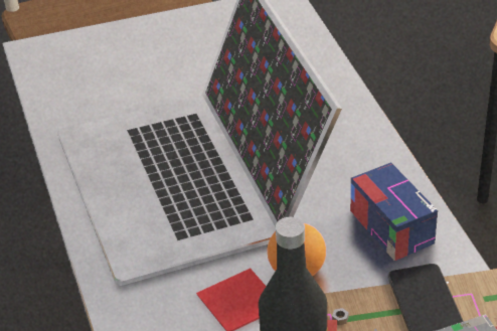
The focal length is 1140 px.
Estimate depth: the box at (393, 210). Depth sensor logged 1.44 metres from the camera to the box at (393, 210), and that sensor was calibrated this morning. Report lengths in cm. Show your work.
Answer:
Distance from the camera ≈ 144.0 cm (from the question)
So the depth is 144.0 cm.
